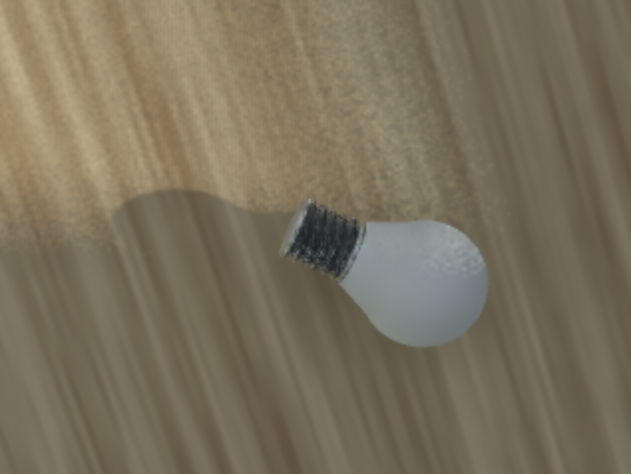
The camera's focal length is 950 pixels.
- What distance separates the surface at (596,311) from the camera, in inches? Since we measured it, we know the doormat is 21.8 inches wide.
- Approximately 8.7 inches
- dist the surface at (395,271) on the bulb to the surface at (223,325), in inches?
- Approximately 1.7 inches
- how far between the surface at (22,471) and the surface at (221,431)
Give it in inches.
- Approximately 1.9 inches
